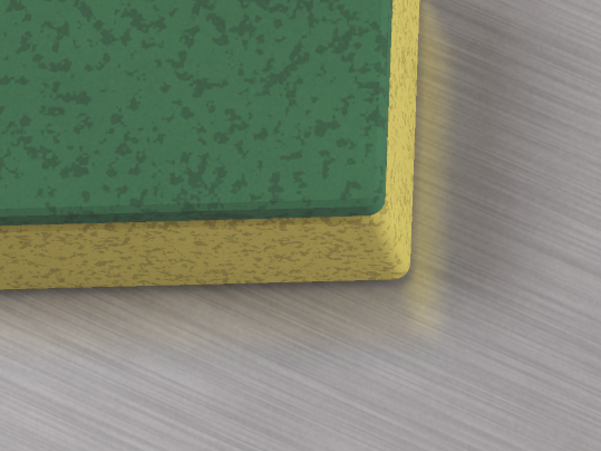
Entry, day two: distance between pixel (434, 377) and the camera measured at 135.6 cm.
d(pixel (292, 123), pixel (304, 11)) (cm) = 2.6
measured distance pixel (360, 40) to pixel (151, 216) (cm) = 5.8
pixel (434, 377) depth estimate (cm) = 135.6
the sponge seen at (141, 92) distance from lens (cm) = 134.4
